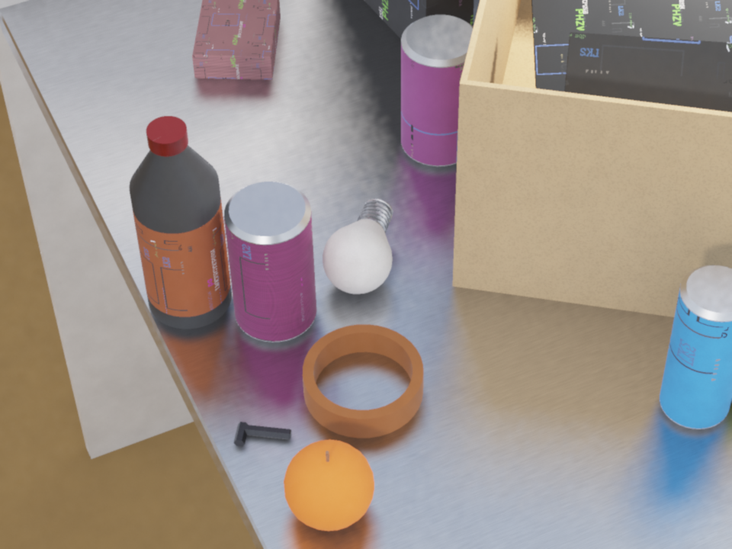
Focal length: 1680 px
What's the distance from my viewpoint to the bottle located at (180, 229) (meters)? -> 1.26
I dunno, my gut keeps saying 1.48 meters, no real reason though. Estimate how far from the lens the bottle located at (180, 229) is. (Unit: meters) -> 1.26
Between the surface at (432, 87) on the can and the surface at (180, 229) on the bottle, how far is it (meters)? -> 0.27
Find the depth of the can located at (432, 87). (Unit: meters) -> 1.39
